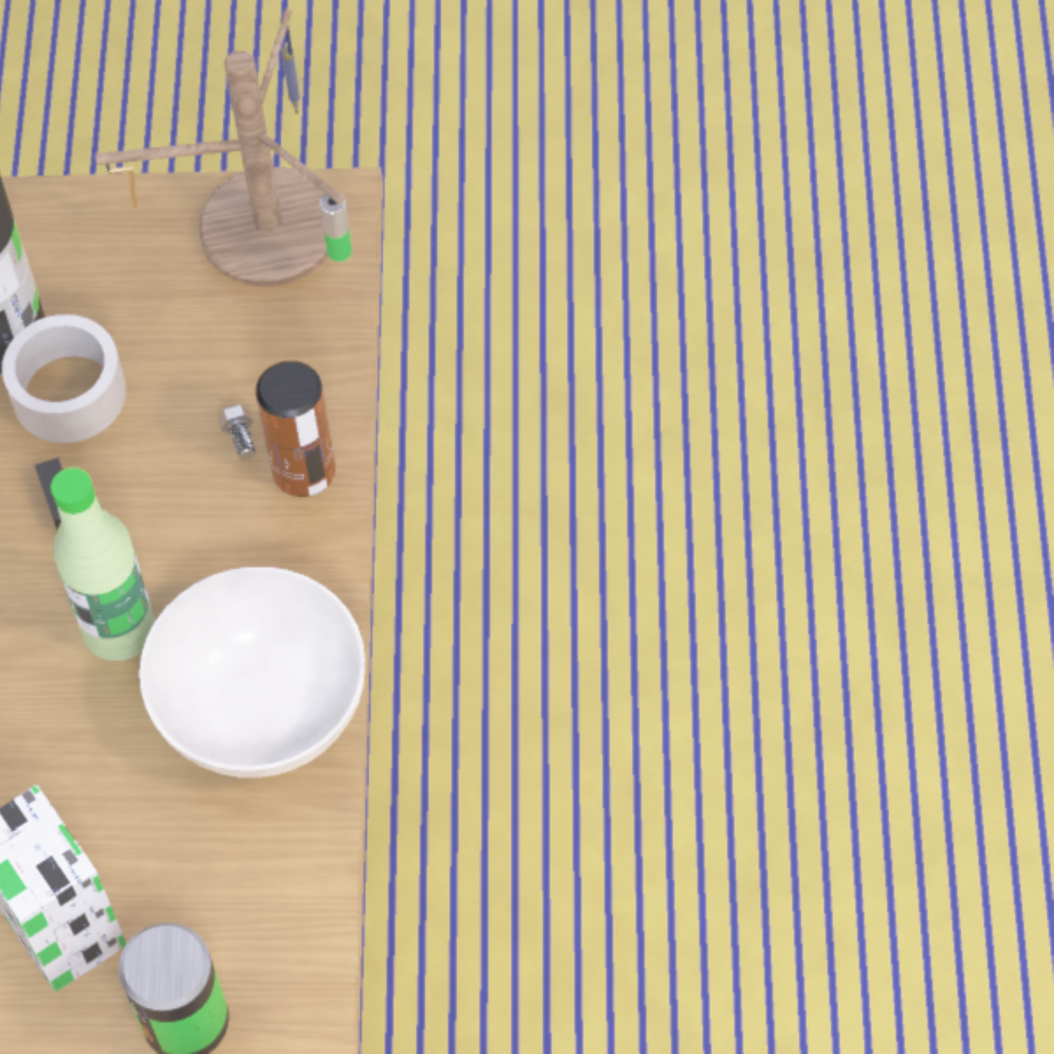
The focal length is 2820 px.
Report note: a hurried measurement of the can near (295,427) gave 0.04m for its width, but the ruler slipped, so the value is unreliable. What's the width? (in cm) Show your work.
Distance from the camera ~ 224.0 cm
Edges: (264, 435), (327, 422)
Span in the image = sqrt((327 - 264)**2 + (435 - 422)**2) = 64 px
Actual span = distance from the camera * span in the image / focal length = 224.0 * 64 / 2820 = 5.1 cm
